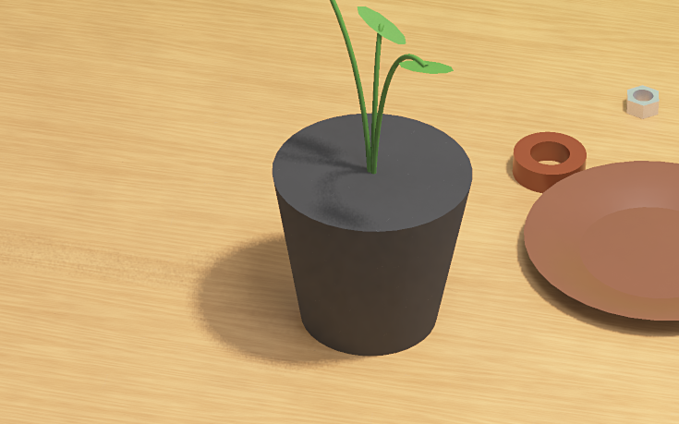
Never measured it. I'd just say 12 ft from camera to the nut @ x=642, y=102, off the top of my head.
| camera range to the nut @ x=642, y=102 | 9.9 ft |
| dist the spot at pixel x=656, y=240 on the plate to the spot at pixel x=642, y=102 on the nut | 0.6 ft |
